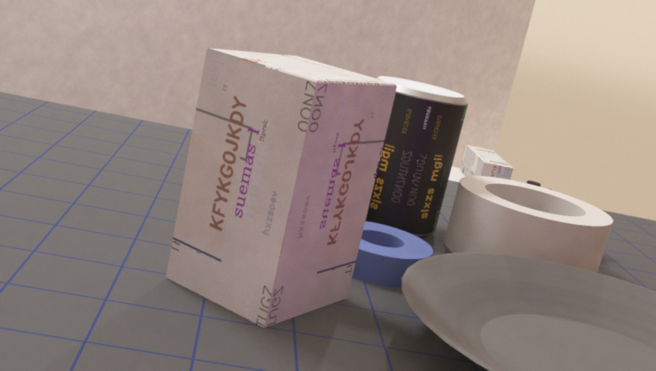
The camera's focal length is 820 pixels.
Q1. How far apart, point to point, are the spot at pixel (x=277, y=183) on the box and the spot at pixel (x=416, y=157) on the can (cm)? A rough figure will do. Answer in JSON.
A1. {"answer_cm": 22}

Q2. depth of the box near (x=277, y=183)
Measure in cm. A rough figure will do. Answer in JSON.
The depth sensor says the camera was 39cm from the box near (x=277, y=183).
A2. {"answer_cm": 39}

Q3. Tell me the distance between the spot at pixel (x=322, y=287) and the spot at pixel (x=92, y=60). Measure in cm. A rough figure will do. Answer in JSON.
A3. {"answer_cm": 373}

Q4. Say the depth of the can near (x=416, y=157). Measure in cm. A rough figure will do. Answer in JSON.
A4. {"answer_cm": 59}

